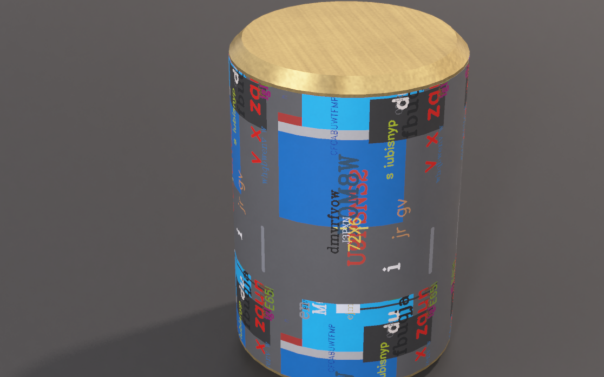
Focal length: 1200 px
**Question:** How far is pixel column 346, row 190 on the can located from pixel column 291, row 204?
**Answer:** Just about 18 mm.

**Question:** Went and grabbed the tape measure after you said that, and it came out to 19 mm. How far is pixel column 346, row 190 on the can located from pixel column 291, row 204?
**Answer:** I'll go with the given 19 mm.

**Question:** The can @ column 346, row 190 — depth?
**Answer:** The camera is 366 mm from the can @ column 346, row 190.

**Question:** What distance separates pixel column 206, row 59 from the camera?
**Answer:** That's 681 mm.

